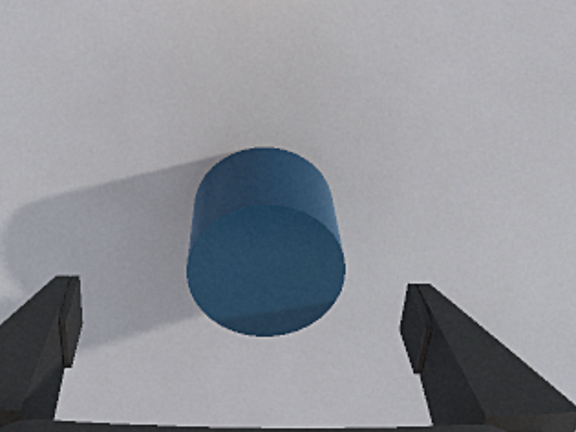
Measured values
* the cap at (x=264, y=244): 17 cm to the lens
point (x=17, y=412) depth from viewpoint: 12 cm
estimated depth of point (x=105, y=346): 22 cm
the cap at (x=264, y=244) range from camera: 17 cm
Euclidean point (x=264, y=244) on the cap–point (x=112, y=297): 6 cm
